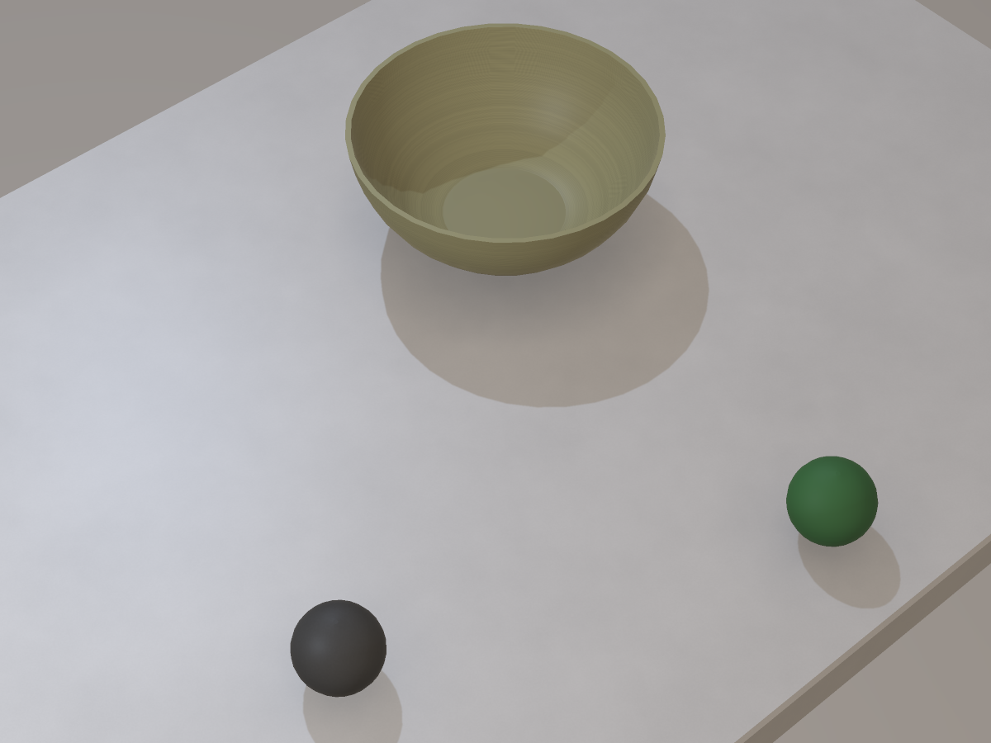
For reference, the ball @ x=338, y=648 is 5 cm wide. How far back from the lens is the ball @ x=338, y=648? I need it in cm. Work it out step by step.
True size ≈ 5.0 cm, as given
Opposite edges: (291, 648), (386, 648)
Size in pixels = 386 − 291 = 95 px
Focal length ≈ 2000 px
Depth = focal length × true size ÷ size in pixels = 2000 × 5.0 ÷ 95 = 105.3 cm
